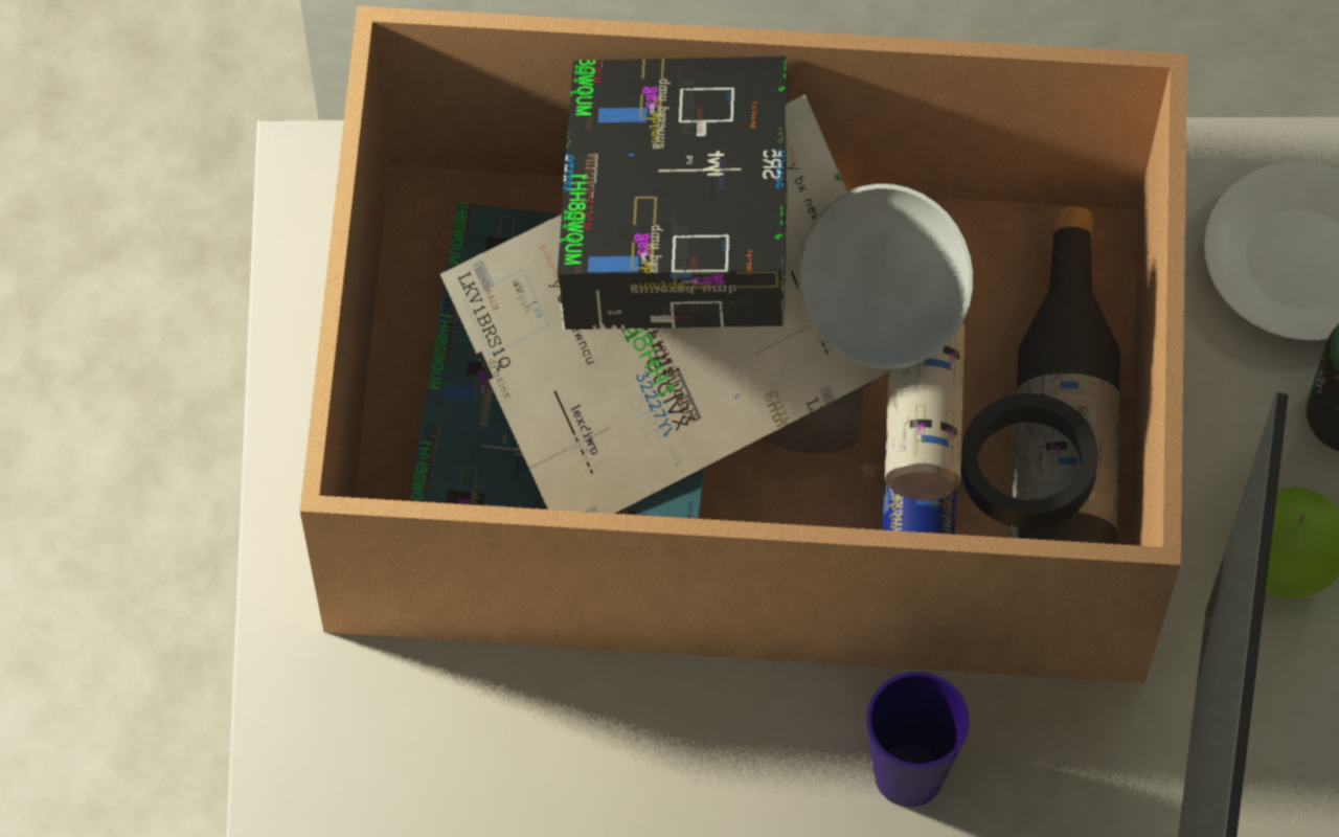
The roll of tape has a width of 0.1 m.
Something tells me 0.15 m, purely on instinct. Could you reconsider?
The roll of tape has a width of 0.1 m.
